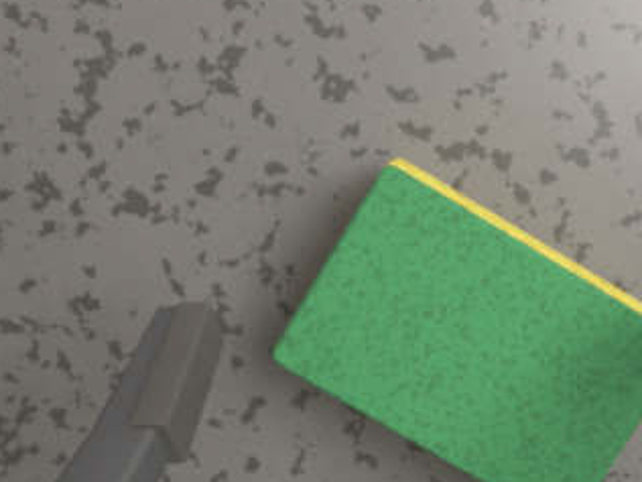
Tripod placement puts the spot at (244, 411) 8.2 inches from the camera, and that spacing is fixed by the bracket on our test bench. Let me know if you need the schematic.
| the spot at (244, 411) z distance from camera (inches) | 8.2 |
